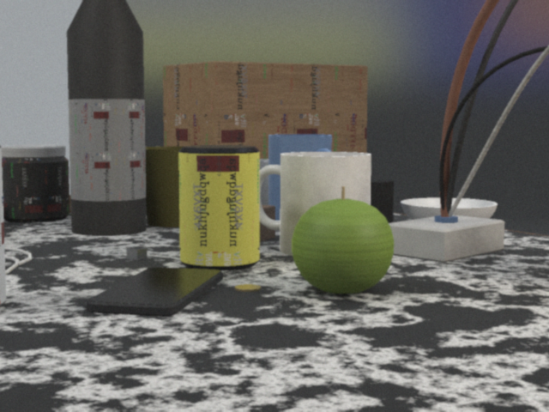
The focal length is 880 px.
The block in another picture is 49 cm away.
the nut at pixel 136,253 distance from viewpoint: 84 cm
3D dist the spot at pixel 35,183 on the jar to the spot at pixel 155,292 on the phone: 50 cm
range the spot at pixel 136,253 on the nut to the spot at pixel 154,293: 19 cm
